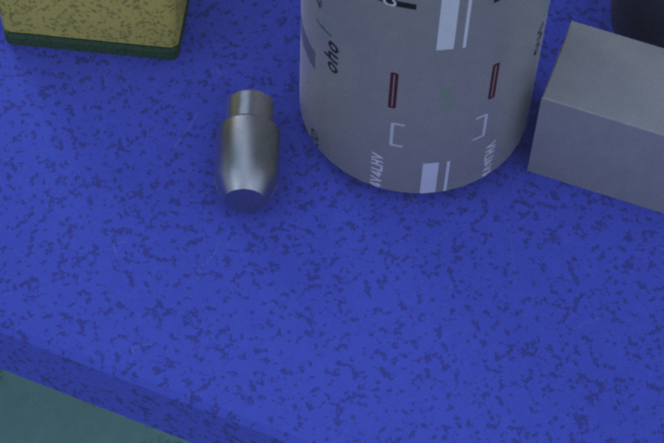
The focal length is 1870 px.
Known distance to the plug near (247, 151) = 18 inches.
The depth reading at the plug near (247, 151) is 18 inches.
